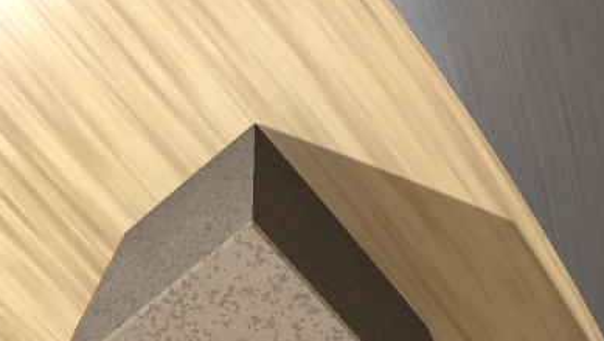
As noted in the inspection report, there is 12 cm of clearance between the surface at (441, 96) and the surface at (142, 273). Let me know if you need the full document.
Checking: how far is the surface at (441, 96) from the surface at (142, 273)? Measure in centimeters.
12 cm
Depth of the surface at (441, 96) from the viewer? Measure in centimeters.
approx. 22.1 cm
